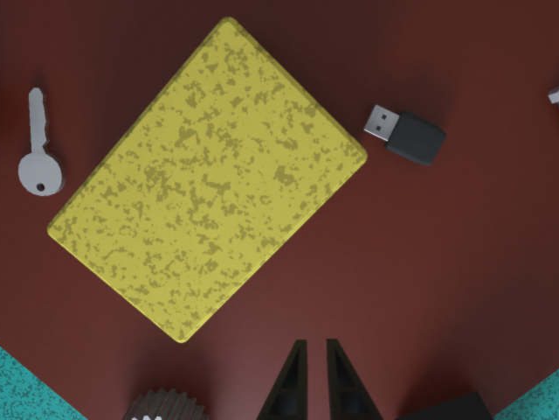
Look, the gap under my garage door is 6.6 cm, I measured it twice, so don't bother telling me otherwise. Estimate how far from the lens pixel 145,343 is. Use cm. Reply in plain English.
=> Measured from the camera, pixel 145,343 is 23cm away.
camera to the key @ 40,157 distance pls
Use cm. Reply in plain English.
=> The key @ 40,157 has a depth from the camera of 20.8cm.
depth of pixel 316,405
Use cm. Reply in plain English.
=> The camera sees pixel 316,405 at a depth of 23cm.
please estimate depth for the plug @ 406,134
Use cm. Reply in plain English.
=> The distance from the camera to the plug @ 406,134 is 18.4cm.
